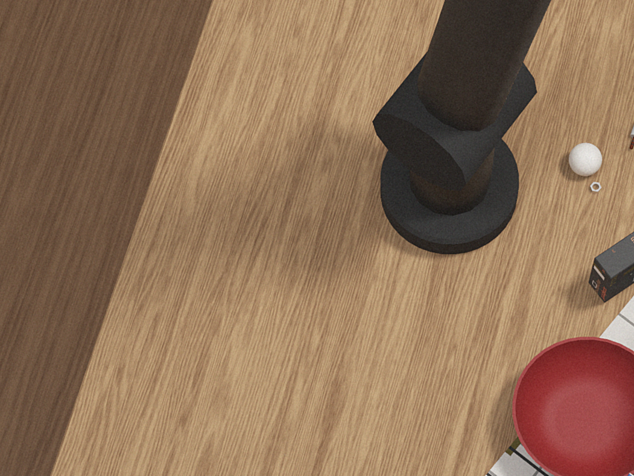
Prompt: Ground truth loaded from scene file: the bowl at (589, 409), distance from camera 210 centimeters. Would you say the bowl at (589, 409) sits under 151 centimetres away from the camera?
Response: no

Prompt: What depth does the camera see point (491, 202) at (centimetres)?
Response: 215 centimetres

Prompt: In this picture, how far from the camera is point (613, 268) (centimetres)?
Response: 209 centimetres

